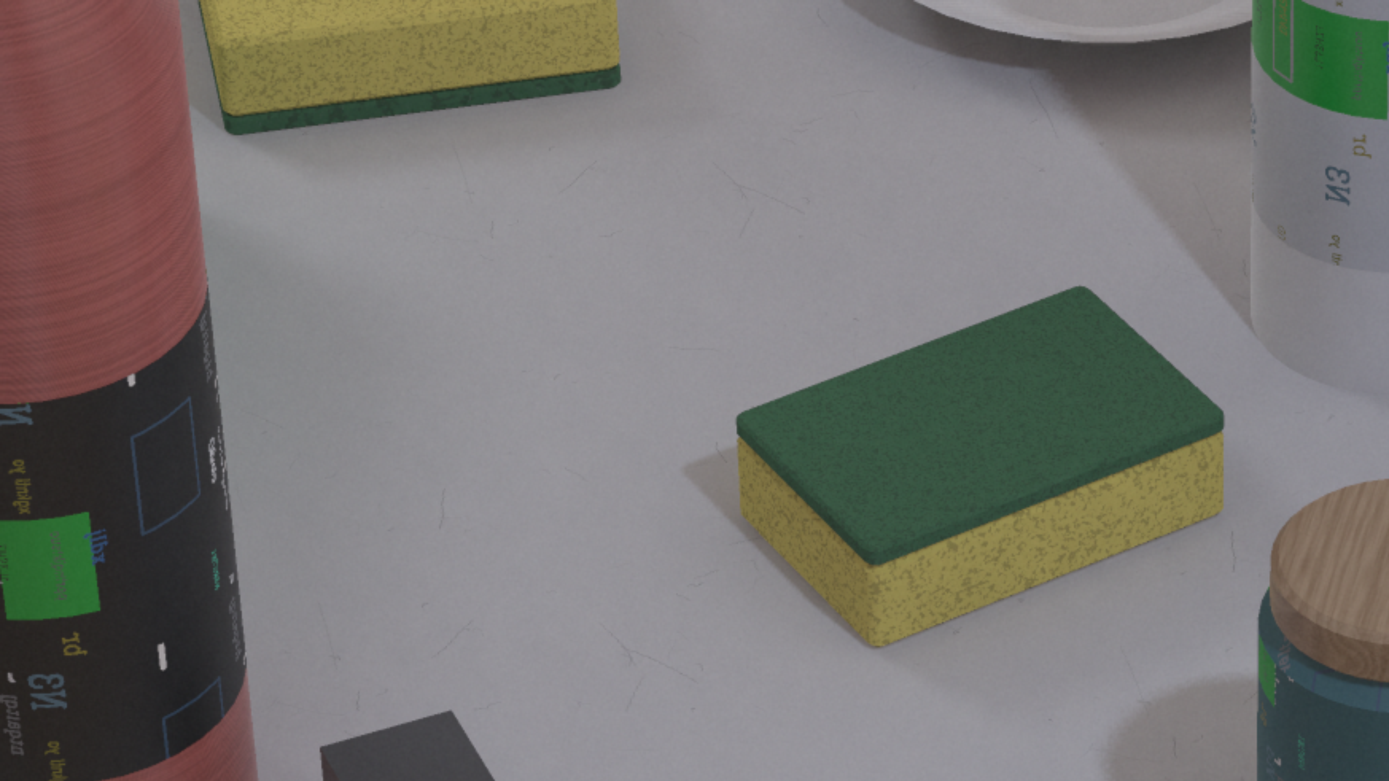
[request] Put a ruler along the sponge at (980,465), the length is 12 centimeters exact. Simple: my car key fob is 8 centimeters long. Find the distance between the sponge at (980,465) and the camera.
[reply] 194 centimeters.
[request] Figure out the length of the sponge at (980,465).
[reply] 12 centimeters.
